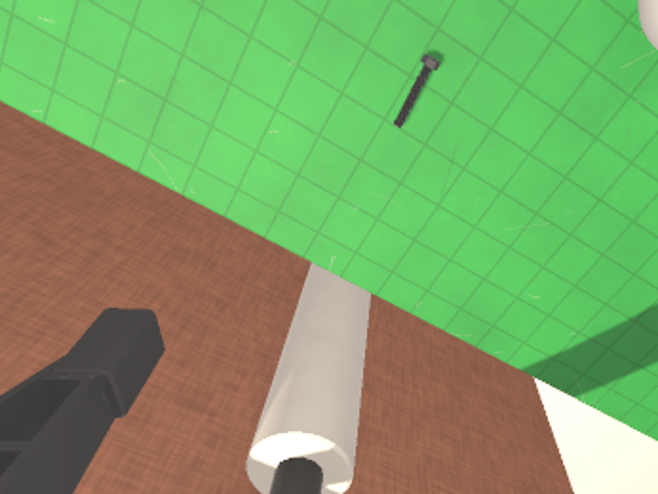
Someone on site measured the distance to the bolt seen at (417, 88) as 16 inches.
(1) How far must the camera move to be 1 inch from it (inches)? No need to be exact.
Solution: 15 inches.
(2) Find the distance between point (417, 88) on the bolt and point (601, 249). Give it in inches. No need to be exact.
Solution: 9 inches.
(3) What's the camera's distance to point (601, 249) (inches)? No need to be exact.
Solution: 18 inches.
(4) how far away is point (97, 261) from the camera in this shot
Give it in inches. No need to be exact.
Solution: 35 inches.
